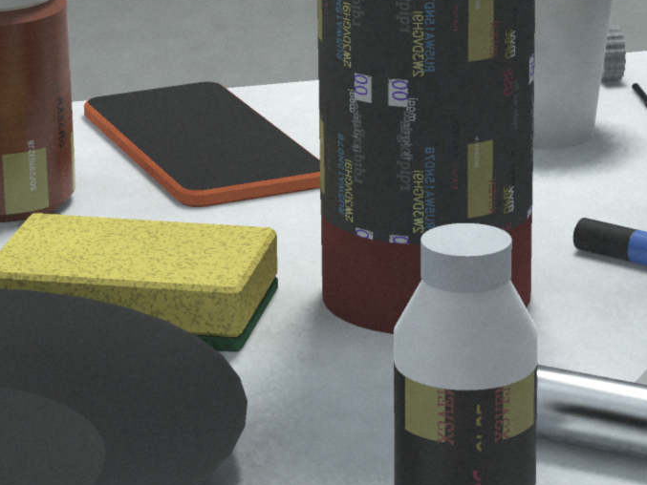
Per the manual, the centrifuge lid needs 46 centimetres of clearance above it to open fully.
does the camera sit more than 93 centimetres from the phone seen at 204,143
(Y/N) Y
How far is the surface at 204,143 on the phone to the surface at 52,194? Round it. 10 centimetres
